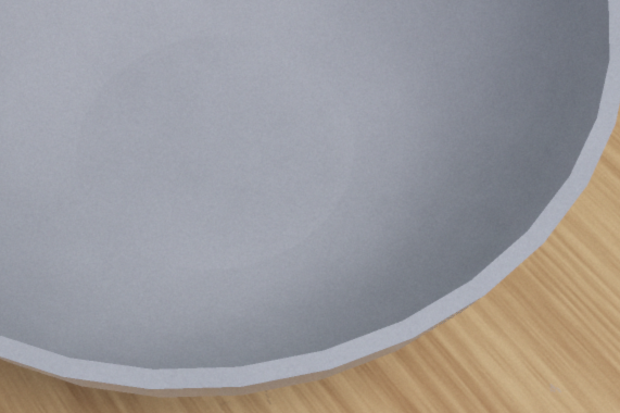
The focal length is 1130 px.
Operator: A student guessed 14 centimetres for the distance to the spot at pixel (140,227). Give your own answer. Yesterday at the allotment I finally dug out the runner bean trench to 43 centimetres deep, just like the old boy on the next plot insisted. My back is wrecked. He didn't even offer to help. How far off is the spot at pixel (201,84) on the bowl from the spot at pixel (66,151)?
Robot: 3.4 centimetres
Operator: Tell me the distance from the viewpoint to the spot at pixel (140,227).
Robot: 23.1 centimetres
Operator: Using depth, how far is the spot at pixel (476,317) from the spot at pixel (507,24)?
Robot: 5.9 centimetres
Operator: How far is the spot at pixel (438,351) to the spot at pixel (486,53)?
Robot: 6.1 centimetres
